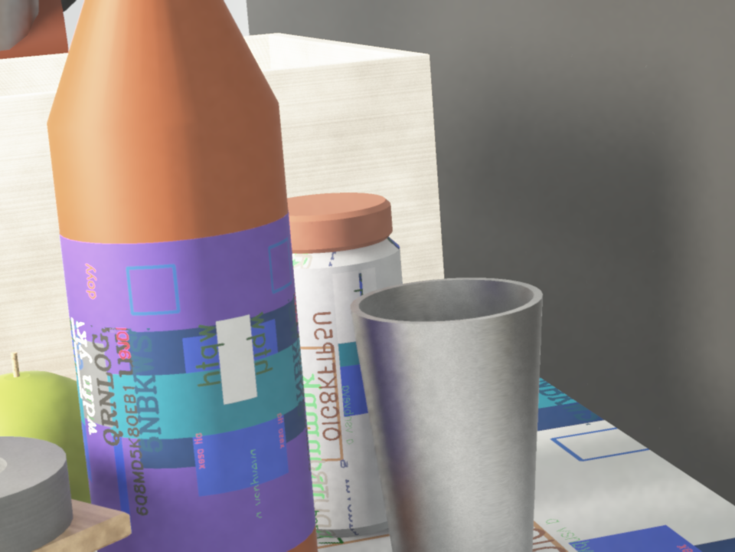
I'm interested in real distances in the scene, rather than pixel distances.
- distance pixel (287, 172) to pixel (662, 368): 34 centimetres.
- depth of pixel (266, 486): 53 centimetres.
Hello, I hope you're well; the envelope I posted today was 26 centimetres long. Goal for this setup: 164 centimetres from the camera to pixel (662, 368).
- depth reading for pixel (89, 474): 54 centimetres.
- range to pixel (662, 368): 107 centimetres.
